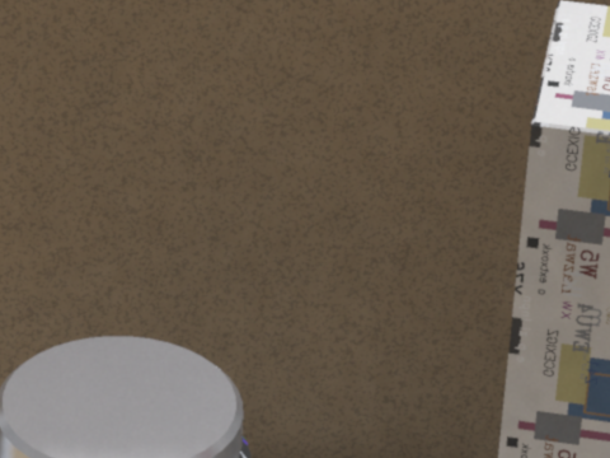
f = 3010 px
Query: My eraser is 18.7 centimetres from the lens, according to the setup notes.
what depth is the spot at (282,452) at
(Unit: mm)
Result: 995 mm
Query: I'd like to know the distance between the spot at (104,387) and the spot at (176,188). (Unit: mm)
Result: 107 mm
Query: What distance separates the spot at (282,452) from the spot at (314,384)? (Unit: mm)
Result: 29 mm
